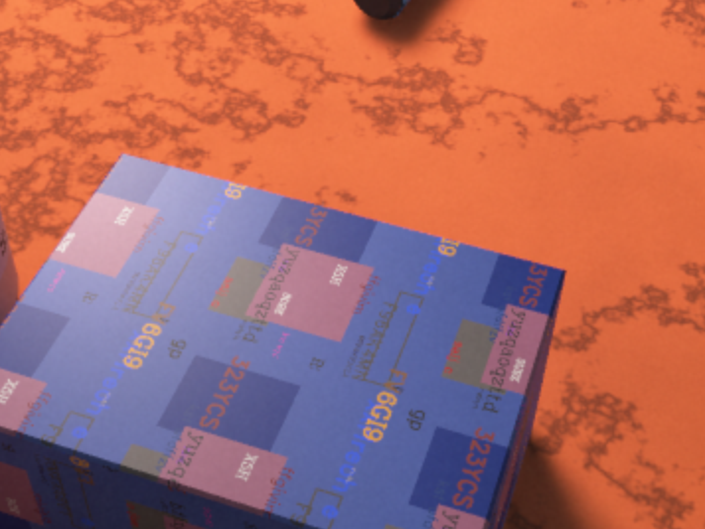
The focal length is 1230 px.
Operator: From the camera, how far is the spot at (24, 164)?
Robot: Roughly 14.9 inches from the viewpoint.
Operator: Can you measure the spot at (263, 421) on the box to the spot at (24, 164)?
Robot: Just about 6.7 inches.
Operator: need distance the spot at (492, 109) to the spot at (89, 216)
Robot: Approximately 6.5 inches.
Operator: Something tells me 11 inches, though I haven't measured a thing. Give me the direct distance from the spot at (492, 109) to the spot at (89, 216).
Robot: Estimated: 6.5 inches.
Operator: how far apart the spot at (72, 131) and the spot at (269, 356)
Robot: It comes to 6.5 inches.
